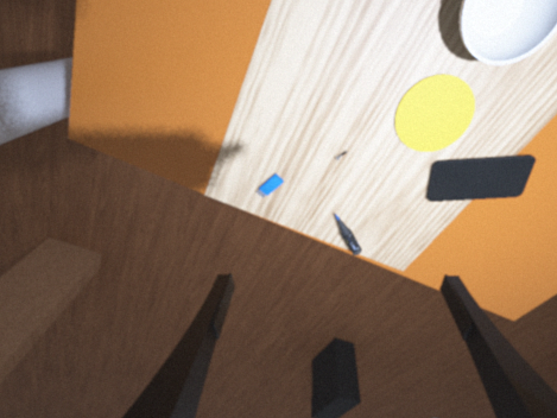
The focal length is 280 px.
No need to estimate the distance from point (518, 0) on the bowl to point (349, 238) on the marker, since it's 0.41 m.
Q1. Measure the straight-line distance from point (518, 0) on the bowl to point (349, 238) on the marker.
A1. 0.41 m

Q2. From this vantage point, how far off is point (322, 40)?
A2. 0.351 m

